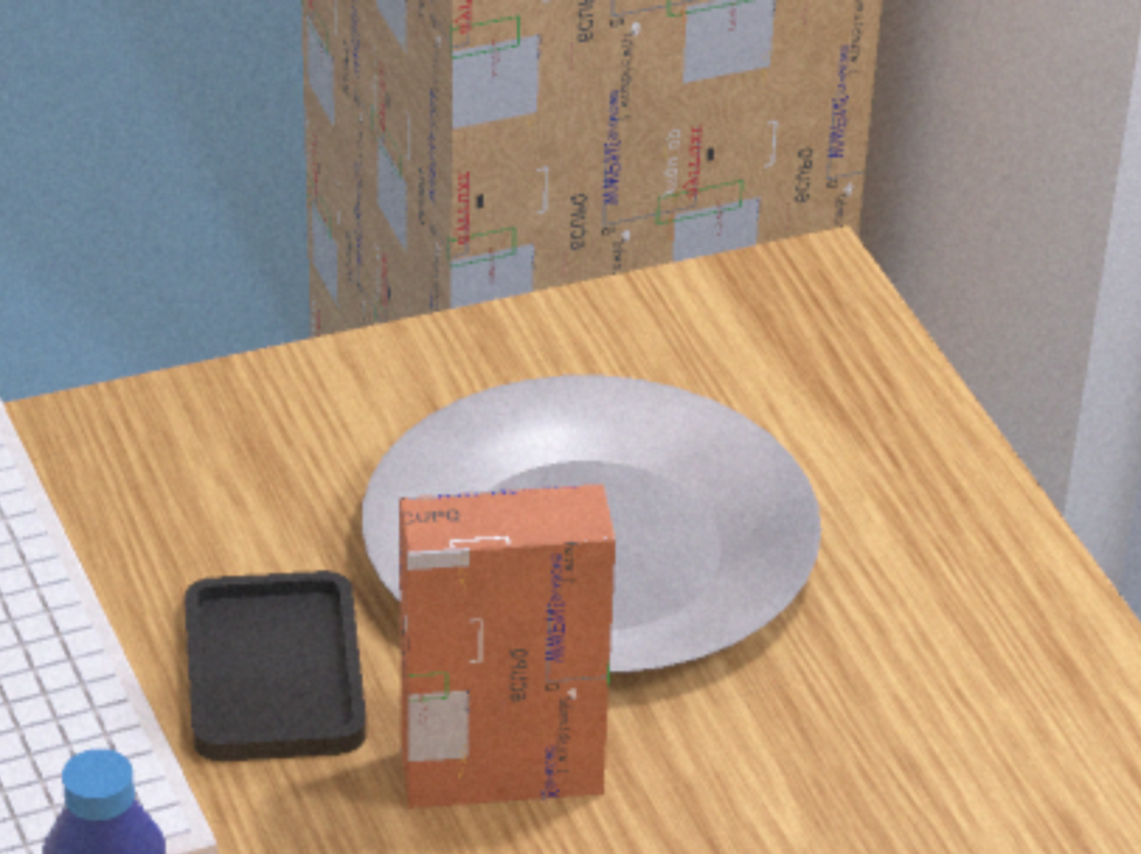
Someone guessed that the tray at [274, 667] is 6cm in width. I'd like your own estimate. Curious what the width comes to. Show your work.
Depth ≈ 174.4 cm
Endpoints: (188, 671), (356, 661)
Apparent span = √((356 − 188)² + (671 − 661)²) = 168 px
Focal length ≈ 3570 px
Actual span = depth × apparent span / focal length = 174.4 × 168 / 3570 = 8.2 cm
